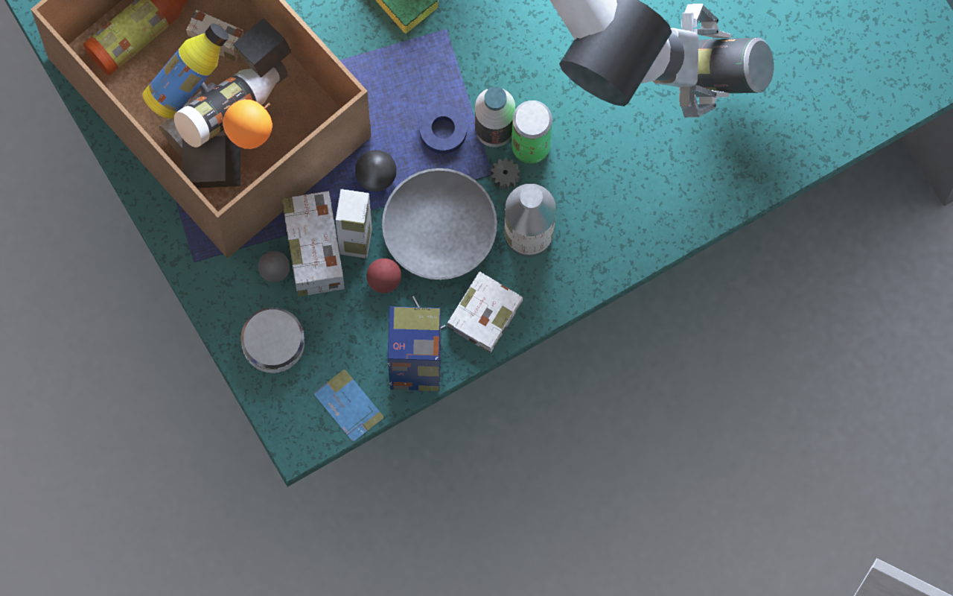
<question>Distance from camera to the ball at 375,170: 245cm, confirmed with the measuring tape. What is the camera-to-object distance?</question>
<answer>245cm.</answer>
